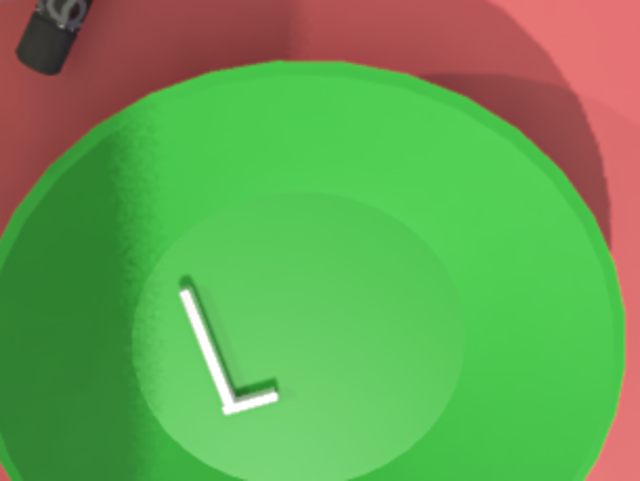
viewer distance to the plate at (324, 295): 0.209 m
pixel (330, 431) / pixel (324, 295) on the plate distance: 0.043 m
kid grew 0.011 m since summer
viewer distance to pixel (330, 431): 0.225 m
